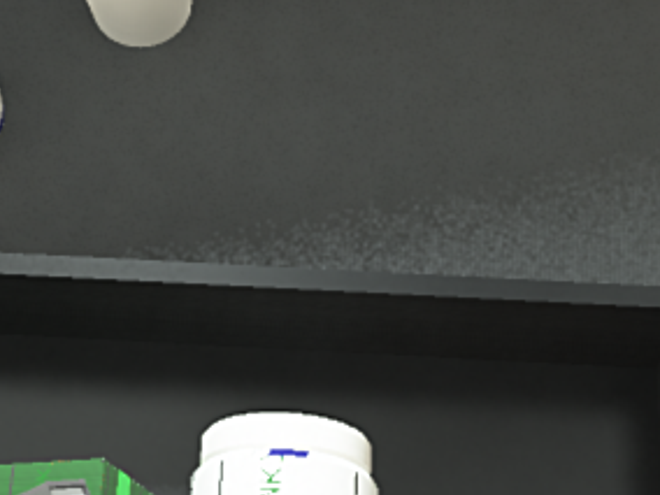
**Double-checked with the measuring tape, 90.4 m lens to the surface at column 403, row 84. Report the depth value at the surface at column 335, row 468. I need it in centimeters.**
around 74 centimetres

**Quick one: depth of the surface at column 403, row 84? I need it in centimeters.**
I think there's been a mix-up: it looks like 90.4 centimetres, not 90.4 m.

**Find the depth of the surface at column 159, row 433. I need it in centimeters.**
around 82 centimetres

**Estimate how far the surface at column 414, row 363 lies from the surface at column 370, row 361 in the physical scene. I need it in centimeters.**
around 2 centimetres

